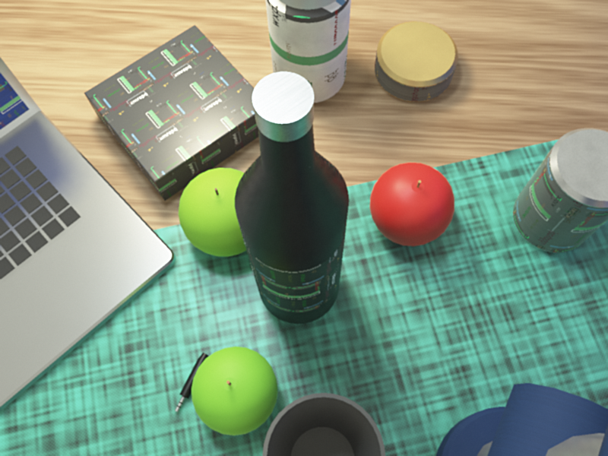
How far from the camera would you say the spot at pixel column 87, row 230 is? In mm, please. approx. 584 mm
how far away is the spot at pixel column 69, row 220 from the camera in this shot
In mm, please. approx. 588 mm
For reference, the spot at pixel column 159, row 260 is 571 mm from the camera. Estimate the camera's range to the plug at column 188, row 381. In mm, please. approx. 529 mm
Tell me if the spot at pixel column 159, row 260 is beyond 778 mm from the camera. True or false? false
